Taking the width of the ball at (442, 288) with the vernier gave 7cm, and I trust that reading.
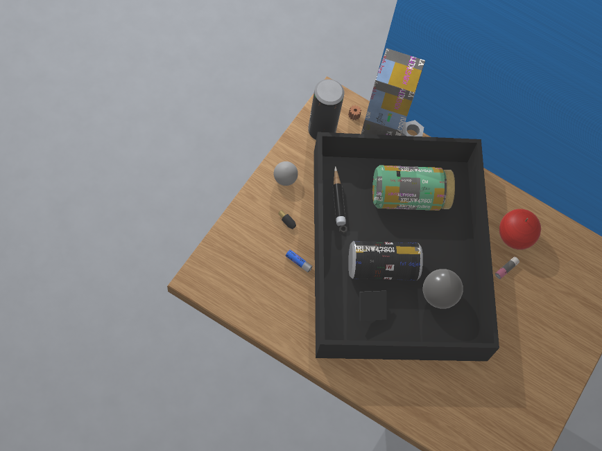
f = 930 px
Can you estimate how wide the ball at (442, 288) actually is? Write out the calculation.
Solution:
Physical span = 7.0 cm (as stated)
There's nothing to calculate: the width is 7.0 cm.
